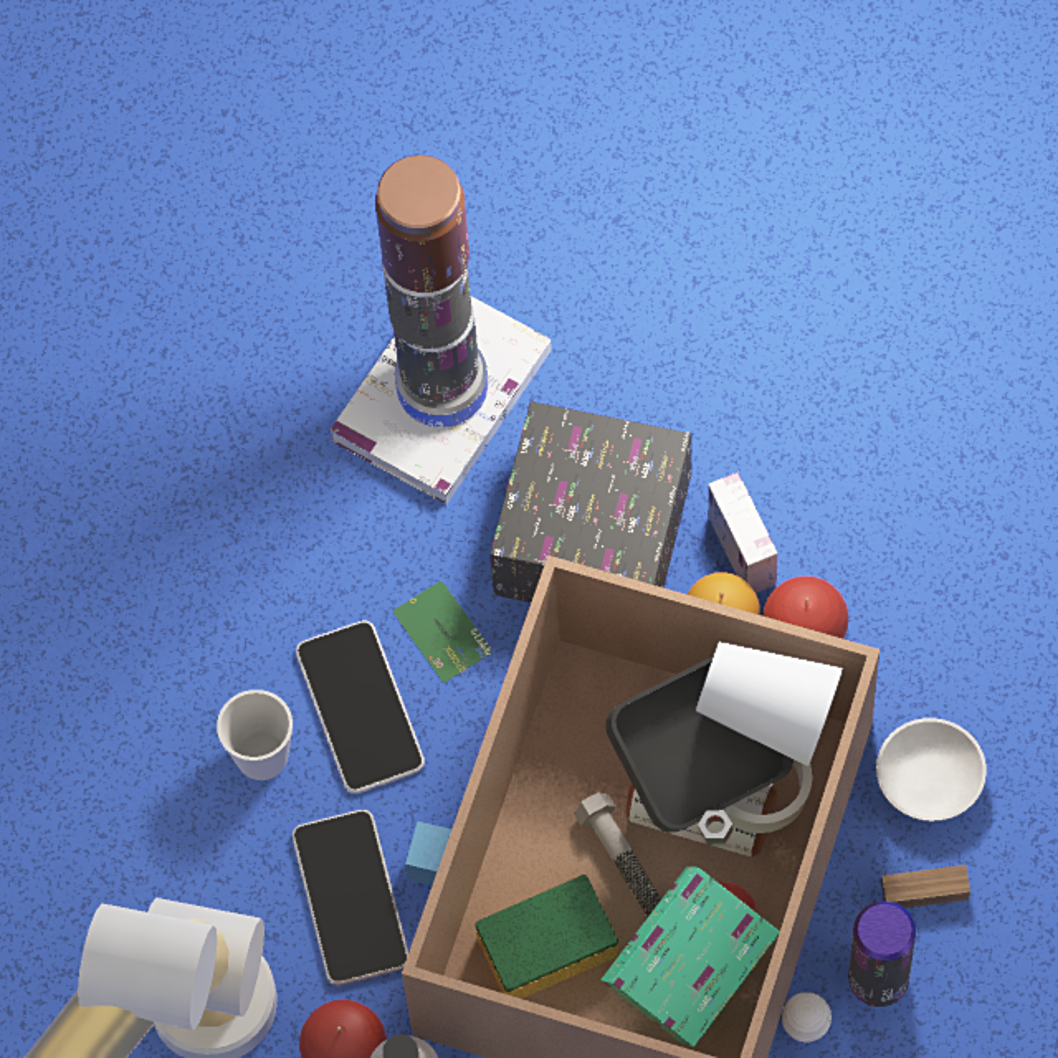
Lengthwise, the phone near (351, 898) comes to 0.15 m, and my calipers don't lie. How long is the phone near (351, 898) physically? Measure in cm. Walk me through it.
Physical size = 15.0 cm (from the question)
So the length is 15.0 cm.
